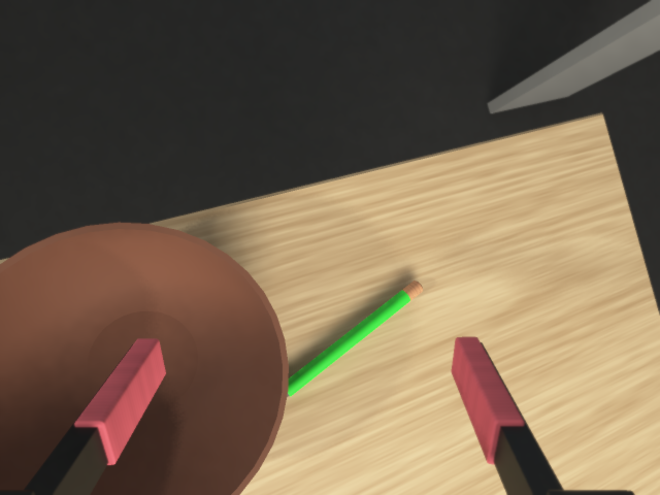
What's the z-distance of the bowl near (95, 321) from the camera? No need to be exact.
About 23 cm.
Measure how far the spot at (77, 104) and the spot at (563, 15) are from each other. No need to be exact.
About 169 cm.
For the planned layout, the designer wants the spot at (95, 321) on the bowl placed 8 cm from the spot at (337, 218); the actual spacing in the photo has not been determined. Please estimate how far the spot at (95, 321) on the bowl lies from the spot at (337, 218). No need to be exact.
About 16 cm.
